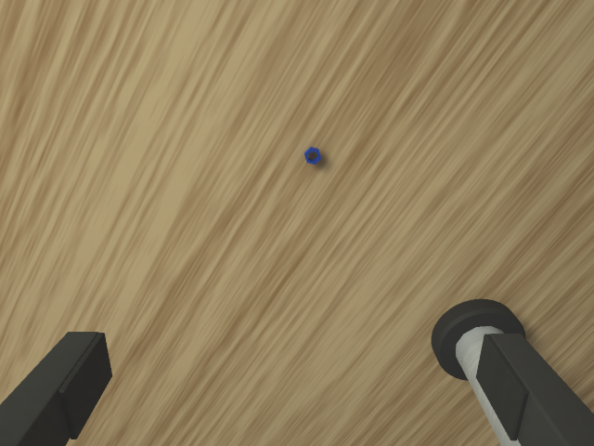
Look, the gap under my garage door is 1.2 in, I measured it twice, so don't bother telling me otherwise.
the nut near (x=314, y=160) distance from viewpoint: 14.8 in
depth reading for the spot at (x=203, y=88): 14 in
